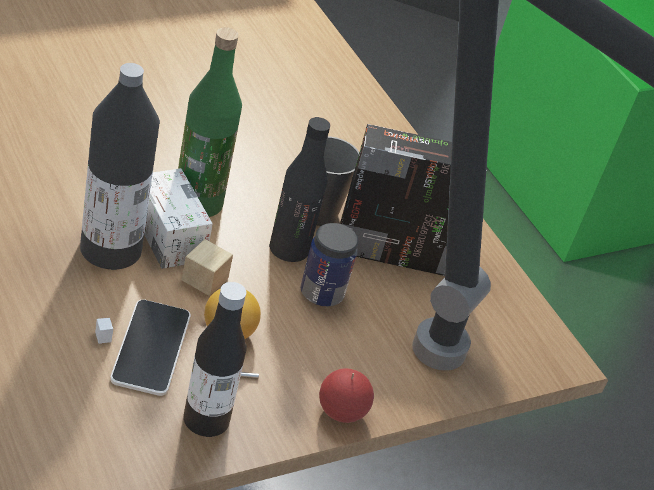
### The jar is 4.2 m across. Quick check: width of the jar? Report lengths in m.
That 4.2 m doesn't fit this picture. I'd estimate 0.06 m.

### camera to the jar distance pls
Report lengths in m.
1.82 m

